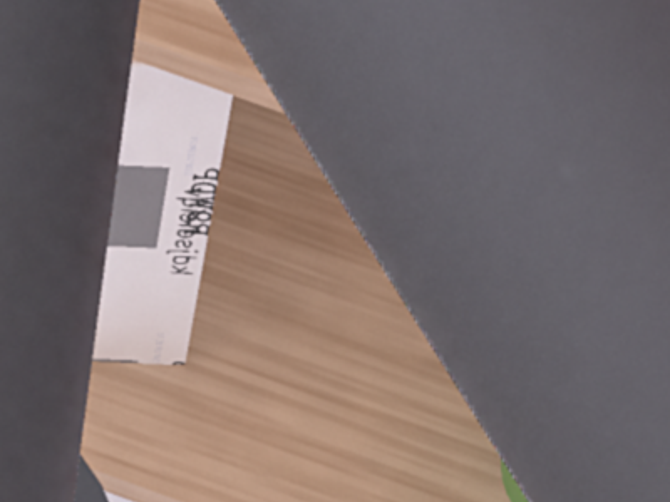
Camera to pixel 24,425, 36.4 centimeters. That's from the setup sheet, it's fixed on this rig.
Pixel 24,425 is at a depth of 36.4 centimeters.
